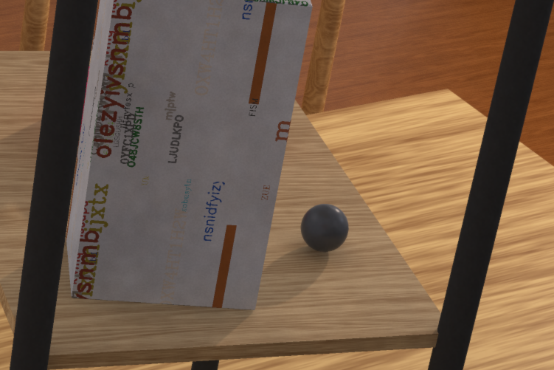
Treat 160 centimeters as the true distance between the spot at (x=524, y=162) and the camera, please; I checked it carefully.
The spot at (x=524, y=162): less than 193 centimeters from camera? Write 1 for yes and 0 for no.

1

